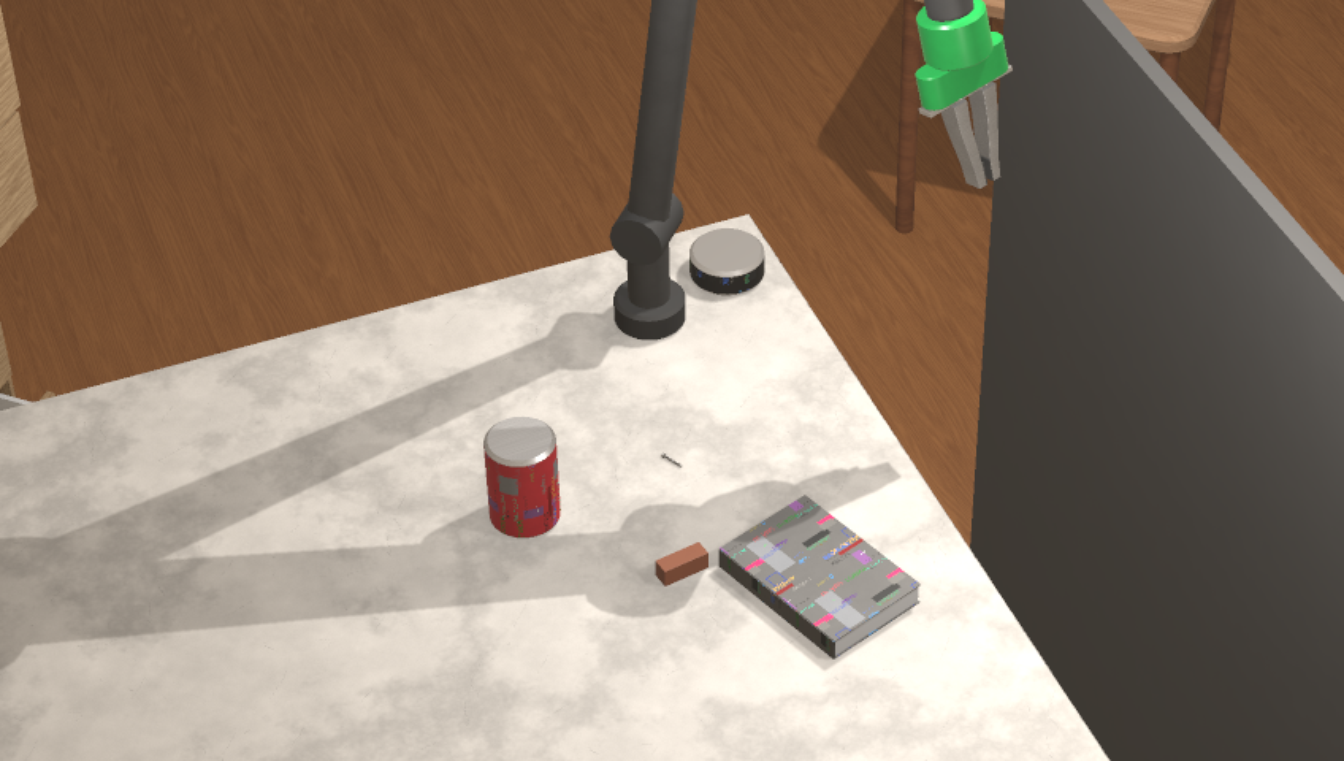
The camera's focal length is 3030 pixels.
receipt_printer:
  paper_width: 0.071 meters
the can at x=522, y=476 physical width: 0.07 meters.
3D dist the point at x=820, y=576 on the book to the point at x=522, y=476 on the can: 0.32 meters.
